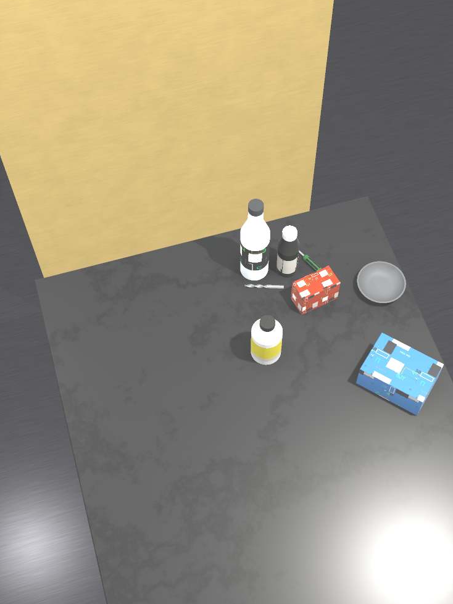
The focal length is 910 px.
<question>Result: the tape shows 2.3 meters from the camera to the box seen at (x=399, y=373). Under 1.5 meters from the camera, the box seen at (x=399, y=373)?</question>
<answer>No.</answer>
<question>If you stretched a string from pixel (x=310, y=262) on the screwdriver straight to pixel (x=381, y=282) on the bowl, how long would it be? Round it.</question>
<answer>Straight line: 0.2 meters.</answer>
